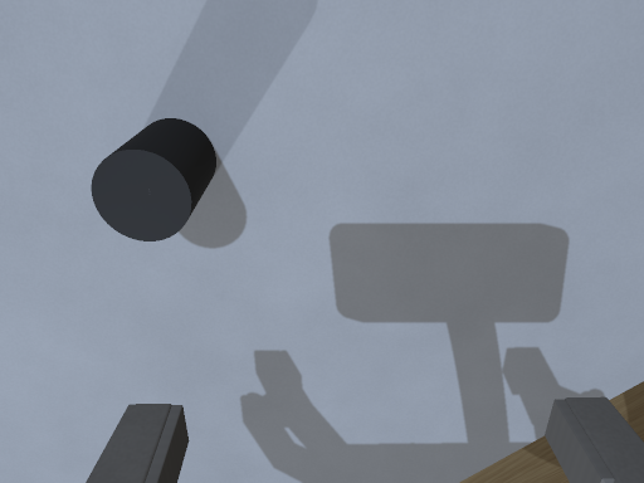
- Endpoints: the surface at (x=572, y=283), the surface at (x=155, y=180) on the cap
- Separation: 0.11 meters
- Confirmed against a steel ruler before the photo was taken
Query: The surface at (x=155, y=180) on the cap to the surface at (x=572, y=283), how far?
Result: 0.11 meters
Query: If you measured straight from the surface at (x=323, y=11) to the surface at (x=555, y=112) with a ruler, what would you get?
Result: 0.057 meters
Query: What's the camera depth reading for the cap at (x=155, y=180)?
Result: 0.092 meters
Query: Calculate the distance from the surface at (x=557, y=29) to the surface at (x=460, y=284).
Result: 0.065 meters
